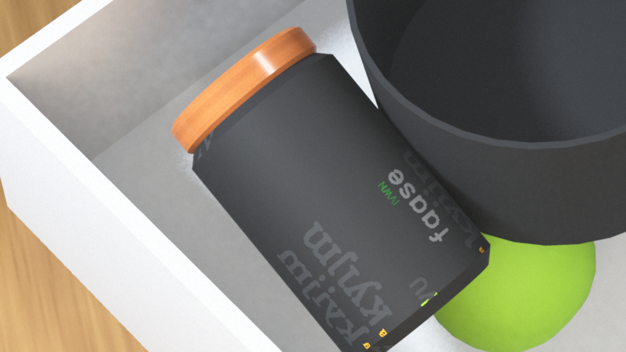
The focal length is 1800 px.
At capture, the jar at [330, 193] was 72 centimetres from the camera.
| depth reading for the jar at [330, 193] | 72 centimetres |
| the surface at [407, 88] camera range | 81.9 centimetres |
